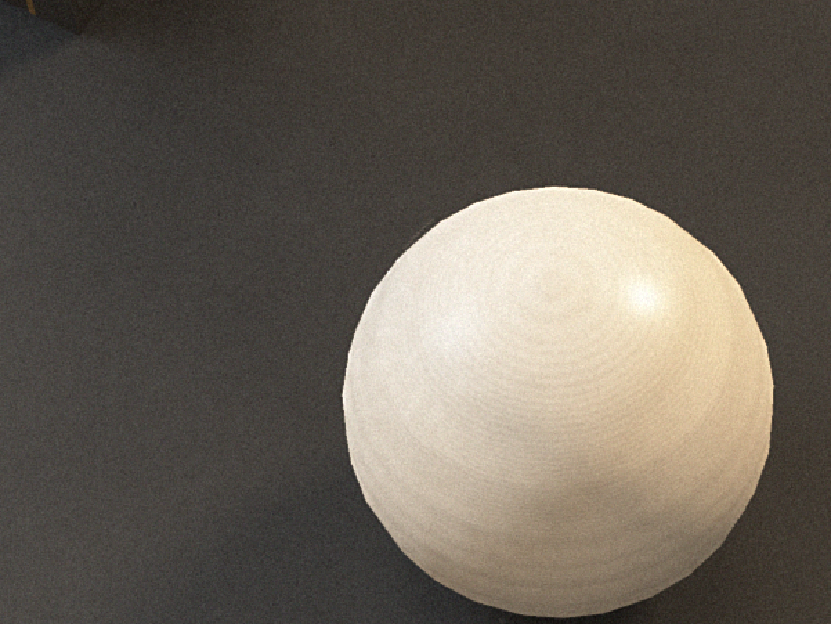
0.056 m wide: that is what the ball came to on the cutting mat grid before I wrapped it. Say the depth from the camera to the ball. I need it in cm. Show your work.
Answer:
Physical size = 5.6 cm (given)
Opposite edges: (345, 428), (771, 375)
Apparent size = √((771 - 345)² + (428 - 375)²) = 429 px
Focal length ≈ 3430 px
Depth = focal length · physical size / apparent size = 3430 · 5.6 / 429 = 44.8 cm
